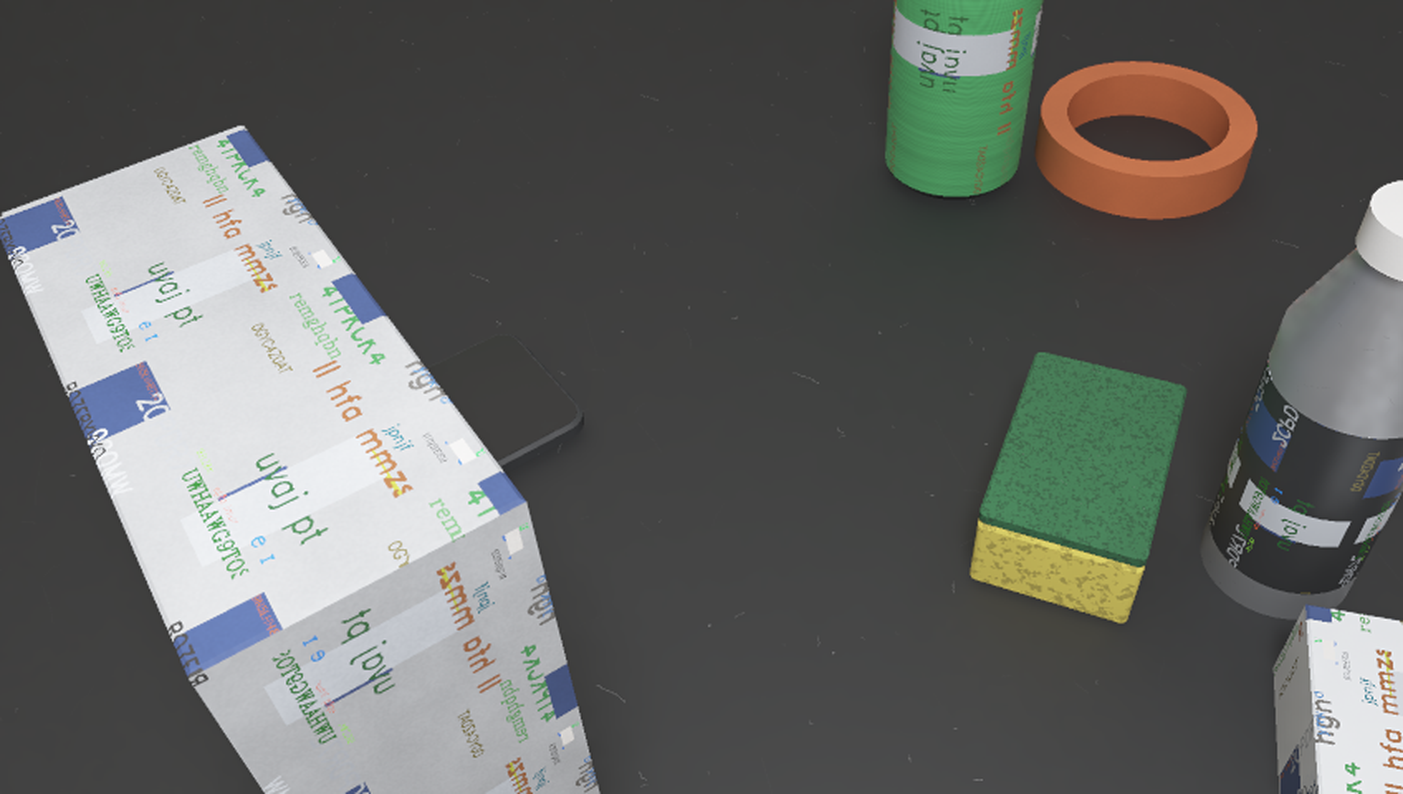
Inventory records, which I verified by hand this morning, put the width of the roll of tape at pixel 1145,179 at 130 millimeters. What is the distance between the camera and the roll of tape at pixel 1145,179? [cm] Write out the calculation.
Real size = 13.0 cm (from the question)
Opposite edges: (1040, 122), (1247, 157)
Size in pixels = √((1247 − 1040)² + (157 − 122)²) = 210 px
Focal length ≈ 1240 px
Depth = focal length × real size / size in pixels = 1240 × 13.0 / 210 = 76.8 cm
